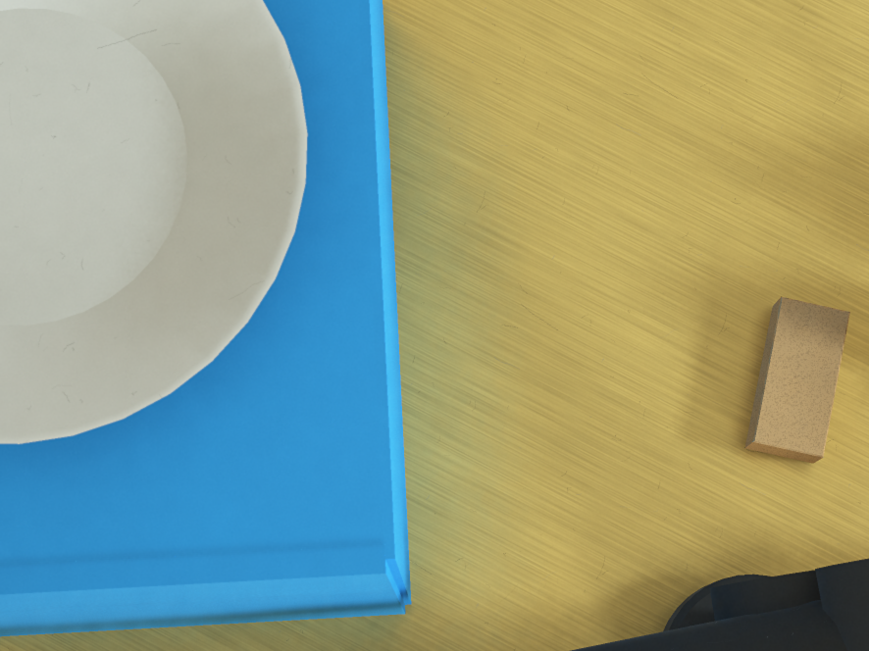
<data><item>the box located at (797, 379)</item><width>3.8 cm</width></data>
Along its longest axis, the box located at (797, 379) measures 7.7 cm.
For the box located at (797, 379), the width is 3.8 cm.
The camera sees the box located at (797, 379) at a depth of 93.5 cm.
